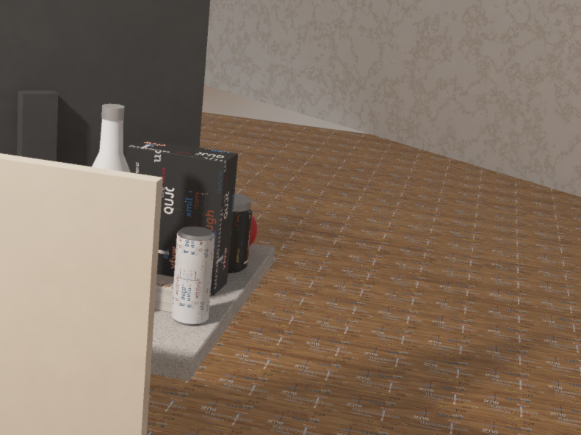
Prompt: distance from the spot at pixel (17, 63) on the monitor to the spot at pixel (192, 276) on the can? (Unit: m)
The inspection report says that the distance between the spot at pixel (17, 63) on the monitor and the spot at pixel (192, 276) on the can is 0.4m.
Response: 0.4m

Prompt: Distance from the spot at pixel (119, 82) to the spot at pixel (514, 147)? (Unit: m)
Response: About 3.8m

